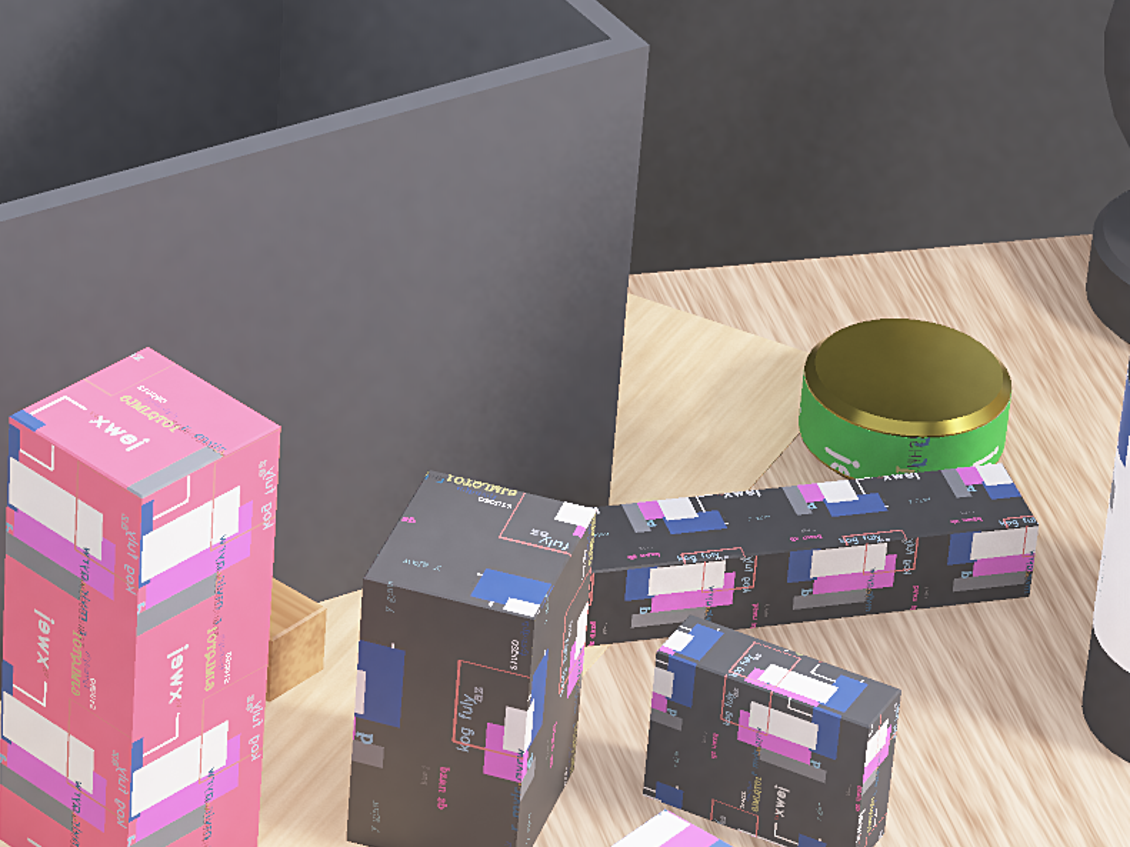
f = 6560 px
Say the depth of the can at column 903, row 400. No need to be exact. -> 2.7 meters
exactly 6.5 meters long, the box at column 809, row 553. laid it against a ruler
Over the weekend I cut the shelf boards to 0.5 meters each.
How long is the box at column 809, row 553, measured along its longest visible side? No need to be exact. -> Roughly 0.2 meters. The 6.5 meters figure must have the wrong number or unit.
